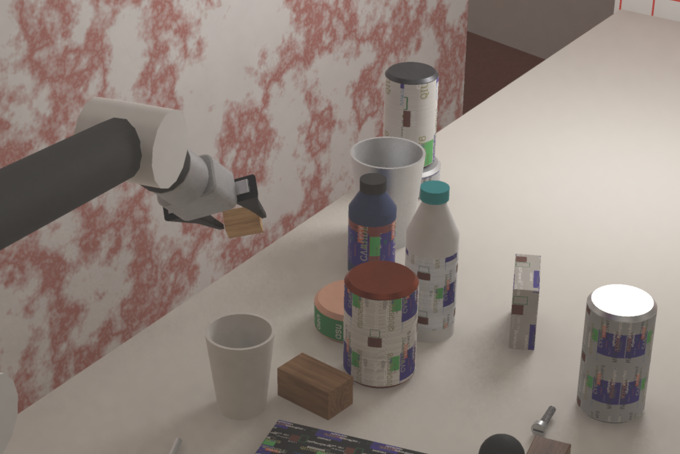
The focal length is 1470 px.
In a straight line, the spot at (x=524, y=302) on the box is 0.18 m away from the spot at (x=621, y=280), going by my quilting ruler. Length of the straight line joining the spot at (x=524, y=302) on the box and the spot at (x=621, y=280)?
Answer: 0.18 m
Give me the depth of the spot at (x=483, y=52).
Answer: 3.84 m
